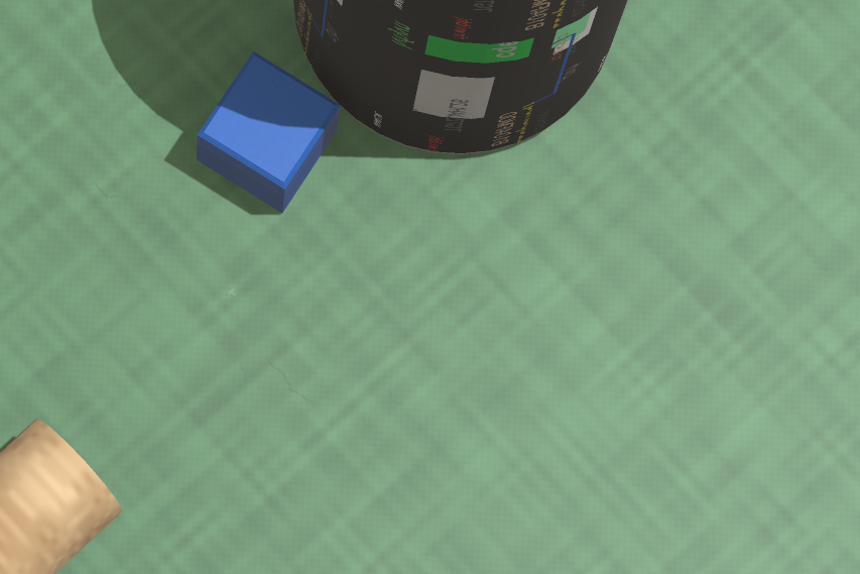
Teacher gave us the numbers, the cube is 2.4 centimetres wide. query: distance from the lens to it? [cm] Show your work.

True span = 2.4 cm (as stated)
Edges: (220, 102), (315, 162)
Span in the image = √((315 − 220)² + (162 − 102)²) = 112 px
Focal length ≈ 3950 px
Distance from the camera = focal length × true span ÷ span in the image = 3950 × 2.4 ÷ 112 = 84.6 cm
